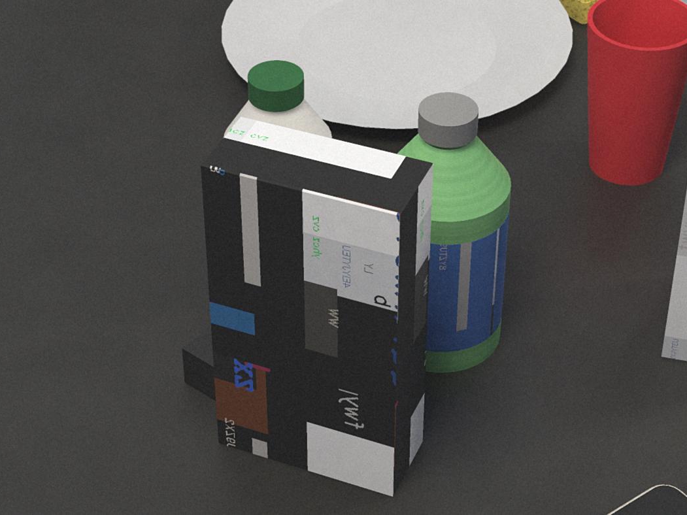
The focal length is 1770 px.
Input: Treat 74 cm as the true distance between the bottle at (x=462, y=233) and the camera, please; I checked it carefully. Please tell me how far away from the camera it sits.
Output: 74 cm
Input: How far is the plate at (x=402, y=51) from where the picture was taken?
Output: 99 cm
